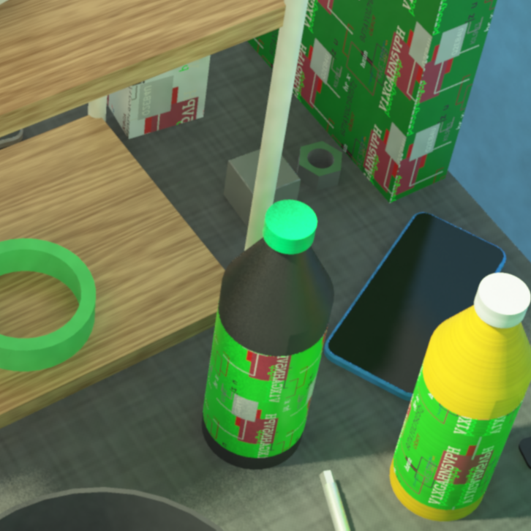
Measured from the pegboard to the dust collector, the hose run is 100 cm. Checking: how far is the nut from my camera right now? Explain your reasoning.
Physical span ≈ 3.3 cm
Edge pixels: (297, 163), (340, 168)
Apparent span = √((340 - 297)² + (168 - 163)²) = 43 px
Focal length ≈ 1620 px
Depth = focal length × physical span / apparent span = 1620 × 3.3 / 43 = 124.3 cm
